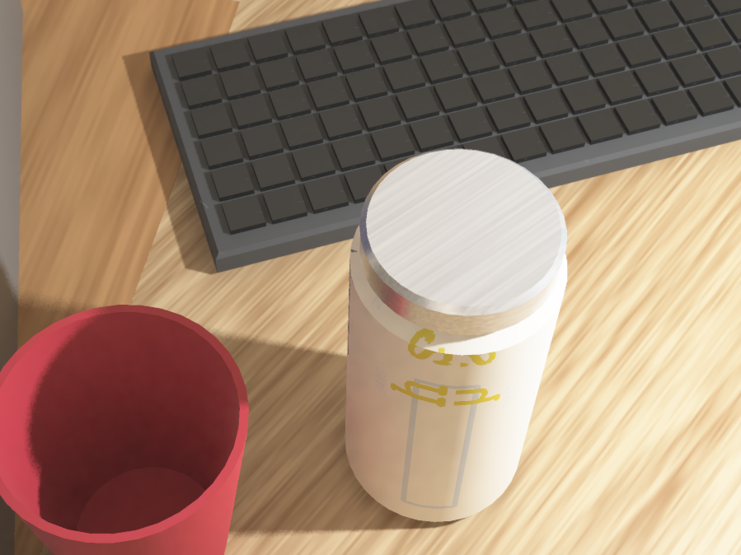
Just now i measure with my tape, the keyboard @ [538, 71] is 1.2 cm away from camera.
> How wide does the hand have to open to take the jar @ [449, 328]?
It's about 6.6 cm across.
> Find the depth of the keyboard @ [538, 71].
Roughly 62.2 cm. The 1.2 cm figure must have the wrong number or unit.
